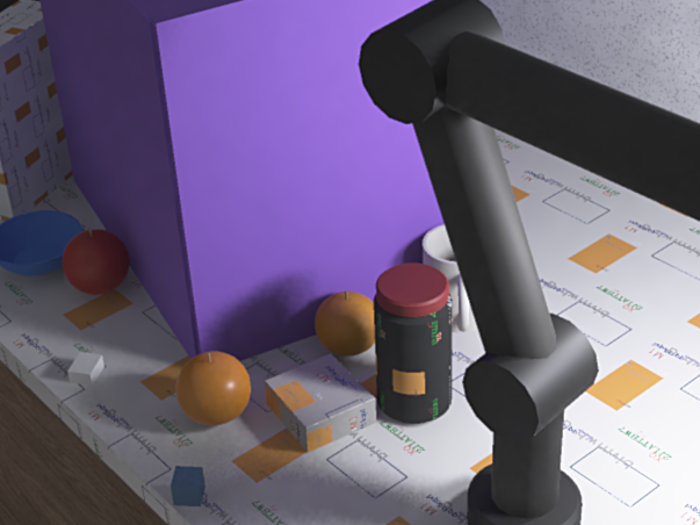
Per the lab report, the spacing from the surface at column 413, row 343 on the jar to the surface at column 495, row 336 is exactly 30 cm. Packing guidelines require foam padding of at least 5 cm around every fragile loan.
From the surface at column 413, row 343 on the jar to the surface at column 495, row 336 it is 30 cm.
